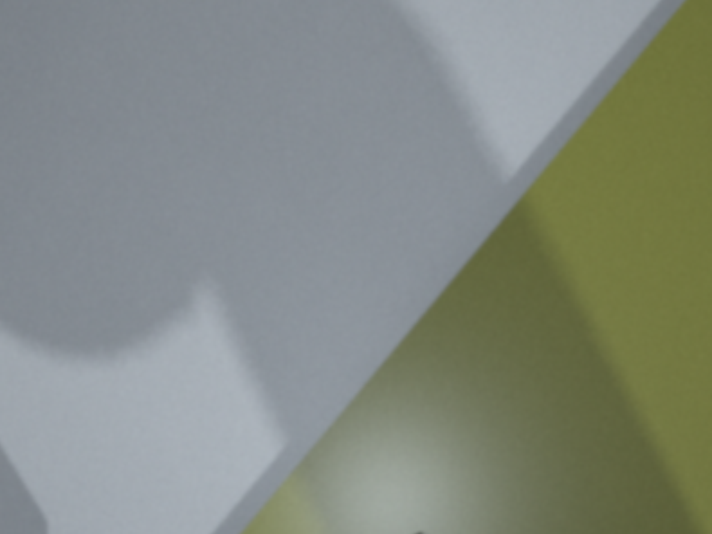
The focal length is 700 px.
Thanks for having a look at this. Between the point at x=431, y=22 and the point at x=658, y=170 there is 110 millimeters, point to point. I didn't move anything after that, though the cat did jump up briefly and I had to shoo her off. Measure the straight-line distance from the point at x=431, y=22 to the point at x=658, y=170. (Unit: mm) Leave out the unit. 110
